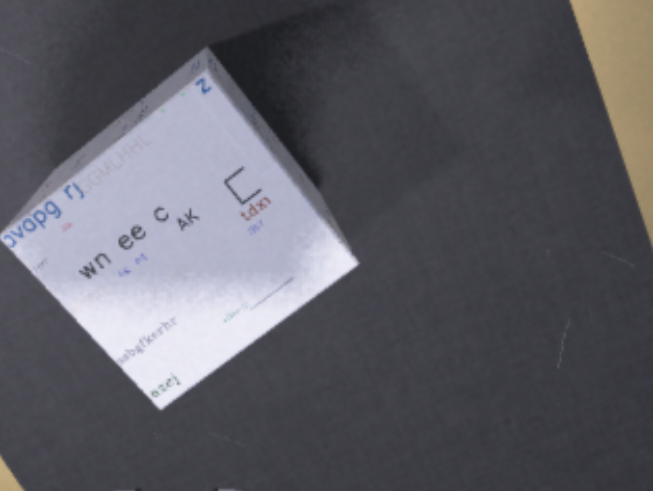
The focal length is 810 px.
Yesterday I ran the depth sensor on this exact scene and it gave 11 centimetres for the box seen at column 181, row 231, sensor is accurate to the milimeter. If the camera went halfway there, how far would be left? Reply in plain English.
That would be 5.5 centimetres.
